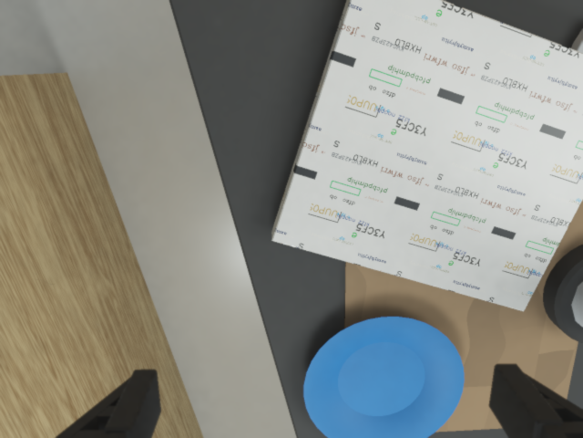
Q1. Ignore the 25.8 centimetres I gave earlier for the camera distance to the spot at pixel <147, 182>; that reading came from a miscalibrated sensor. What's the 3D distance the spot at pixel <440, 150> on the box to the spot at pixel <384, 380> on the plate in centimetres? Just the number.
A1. 21.1

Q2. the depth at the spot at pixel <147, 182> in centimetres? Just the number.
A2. 101.6

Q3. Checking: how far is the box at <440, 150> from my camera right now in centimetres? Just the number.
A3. 33.4

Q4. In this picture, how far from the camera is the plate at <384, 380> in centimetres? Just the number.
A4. 41.5

